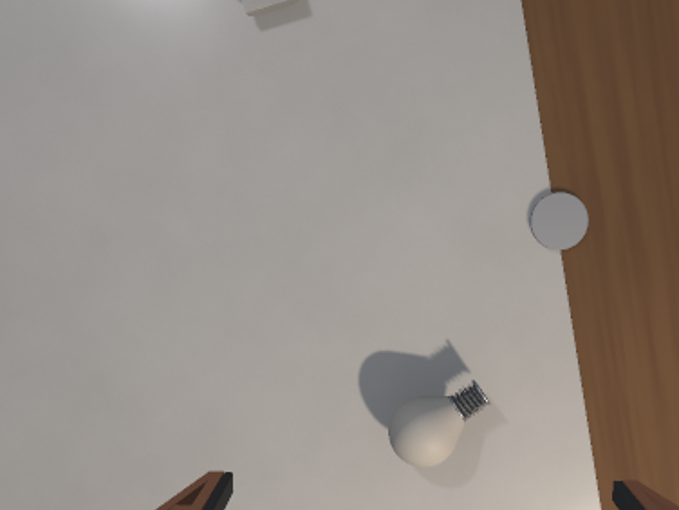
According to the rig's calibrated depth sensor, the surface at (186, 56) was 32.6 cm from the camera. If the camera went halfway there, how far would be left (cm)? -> 16.3 cm
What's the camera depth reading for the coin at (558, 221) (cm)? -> 31.3 cm
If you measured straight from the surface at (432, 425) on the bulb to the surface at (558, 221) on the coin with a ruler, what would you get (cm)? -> 10.7 cm
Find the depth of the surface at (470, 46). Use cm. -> 31.6 cm
